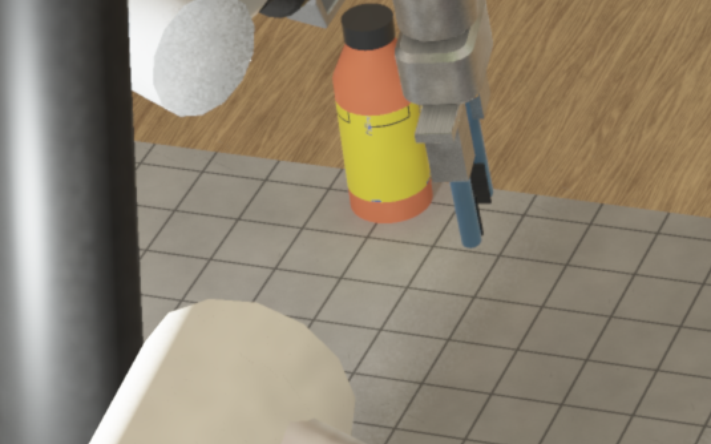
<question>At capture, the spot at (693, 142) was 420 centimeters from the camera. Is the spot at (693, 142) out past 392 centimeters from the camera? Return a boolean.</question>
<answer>True</answer>
